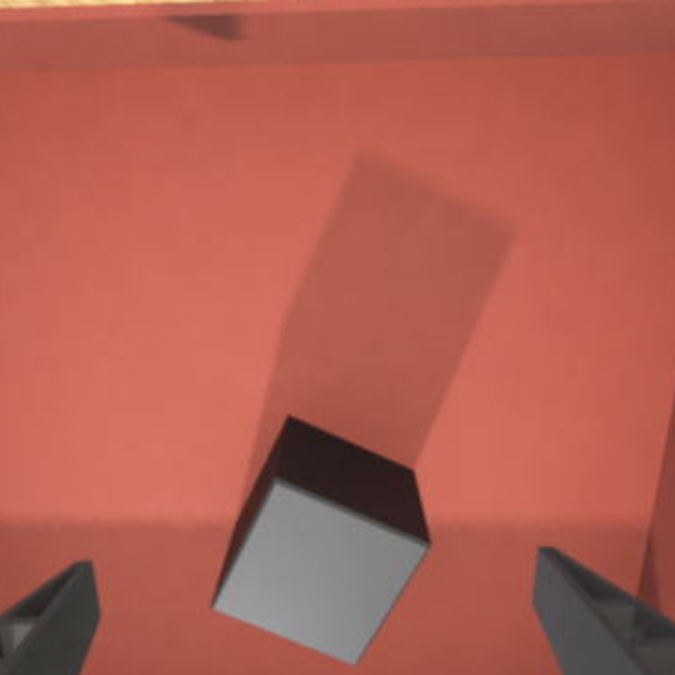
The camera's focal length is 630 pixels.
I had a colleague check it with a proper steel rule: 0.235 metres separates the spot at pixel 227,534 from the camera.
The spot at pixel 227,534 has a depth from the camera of 0.235 metres.
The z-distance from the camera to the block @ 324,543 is 0.179 metres.
